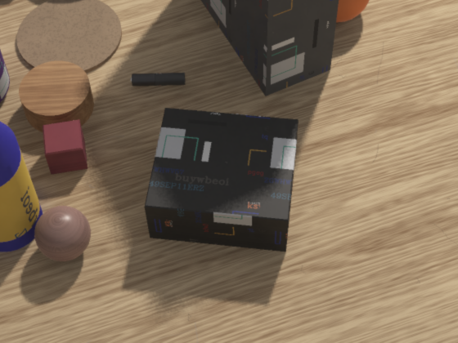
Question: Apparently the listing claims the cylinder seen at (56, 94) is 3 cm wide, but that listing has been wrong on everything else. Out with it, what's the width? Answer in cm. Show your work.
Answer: Depth ~ 70.5 cm
Endpoints: (21, 101), (91, 89)
Size in pixels = sqrt((91 - 21)**2 + (101 - 89)**2) = 71 px
Focal length ~ 890 px
True size = depth * size in pixels / focal length = 70.5 * 71 / 890 = 5.6 cm
